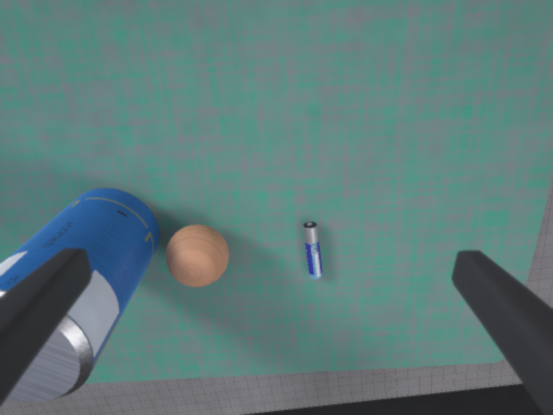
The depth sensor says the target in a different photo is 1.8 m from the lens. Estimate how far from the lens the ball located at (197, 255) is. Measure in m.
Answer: 0.247
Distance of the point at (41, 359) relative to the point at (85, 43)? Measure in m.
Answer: 0.175
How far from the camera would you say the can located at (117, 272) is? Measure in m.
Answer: 0.21
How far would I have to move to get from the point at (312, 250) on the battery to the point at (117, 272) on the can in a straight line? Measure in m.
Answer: 0.132
